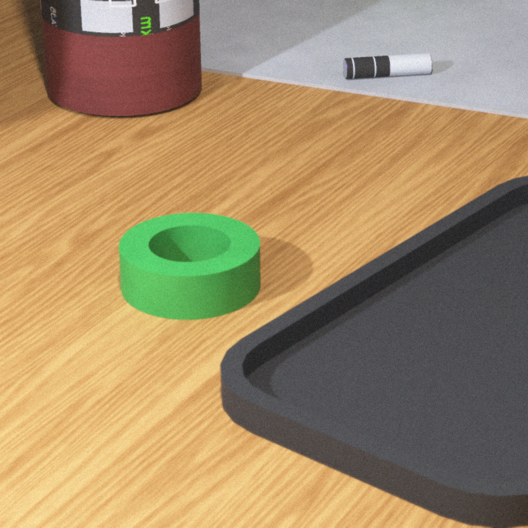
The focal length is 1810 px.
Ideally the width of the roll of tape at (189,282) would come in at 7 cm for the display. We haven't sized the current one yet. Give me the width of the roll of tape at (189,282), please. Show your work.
Distance from the camera ≈ 70.1 cm
Opposite edges: (120, 269), (260, 263)
Apparent span = √((260 − 120)² + (269 − 263)²) = 140 px
Physical span = distance from the camera × apparent span ÷ focal length = 70.1 × 140 ÷ 1810 = 5.4 cm
